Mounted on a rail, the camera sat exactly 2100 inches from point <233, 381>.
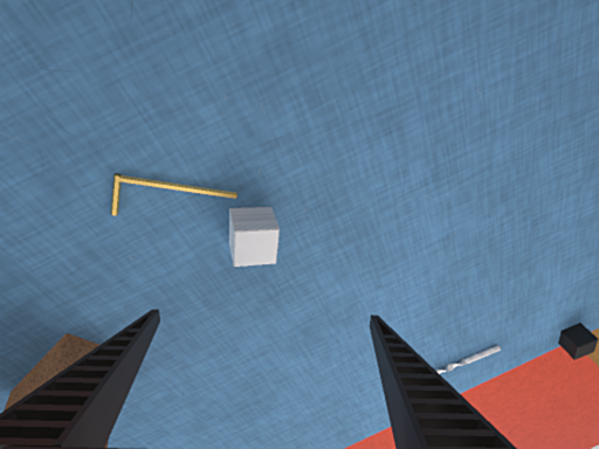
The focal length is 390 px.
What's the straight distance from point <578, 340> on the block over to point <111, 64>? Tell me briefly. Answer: Straight line: 19.9 inches.
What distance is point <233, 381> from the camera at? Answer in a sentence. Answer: It looks closer to 13.6 inches, so I'd double-check that 2100 inches.
